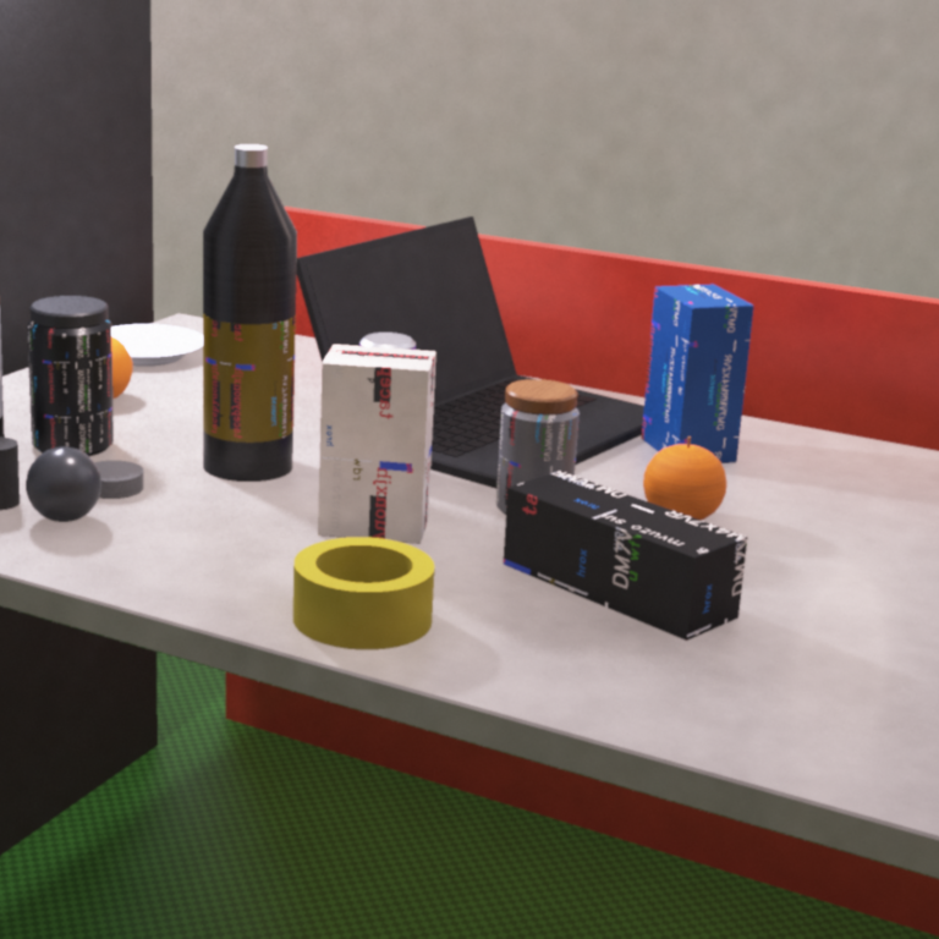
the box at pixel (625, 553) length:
0.7 feet
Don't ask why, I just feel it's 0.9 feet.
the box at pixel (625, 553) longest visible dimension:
0.7 feet
